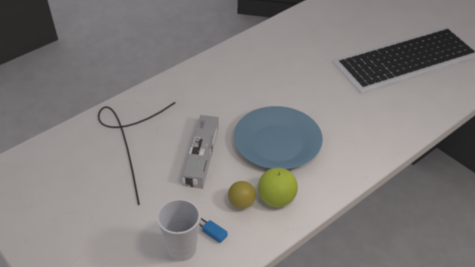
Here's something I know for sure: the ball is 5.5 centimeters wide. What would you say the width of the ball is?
5.5 centimeters

